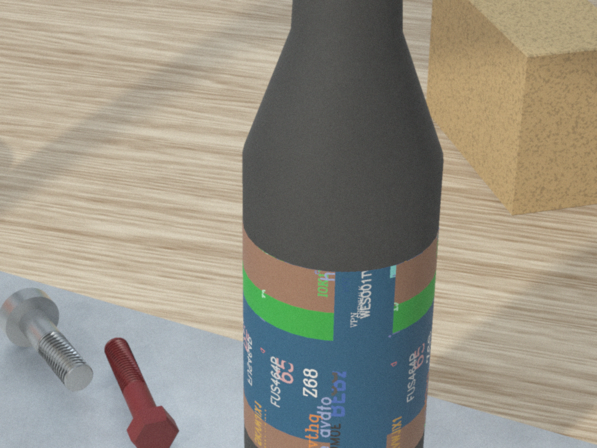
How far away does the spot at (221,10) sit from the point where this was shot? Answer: about 92.6 cm
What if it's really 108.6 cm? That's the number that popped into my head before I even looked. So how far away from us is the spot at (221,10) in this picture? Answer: about 92.6 cm
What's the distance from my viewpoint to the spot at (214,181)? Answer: about 73.2 cm
